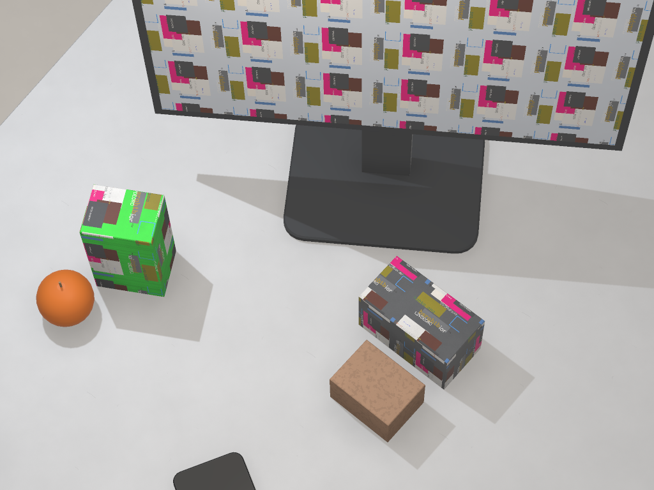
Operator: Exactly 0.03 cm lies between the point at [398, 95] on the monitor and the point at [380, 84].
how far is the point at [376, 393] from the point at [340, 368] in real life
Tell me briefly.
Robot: ~0.05 metres
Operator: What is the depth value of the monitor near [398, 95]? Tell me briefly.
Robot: Roughly 1.71 metres from the viewpoint.
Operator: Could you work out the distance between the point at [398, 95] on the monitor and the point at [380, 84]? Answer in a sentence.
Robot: That 0.03 cm doesn't fit this picture. I'd estimate 0.03 metres.
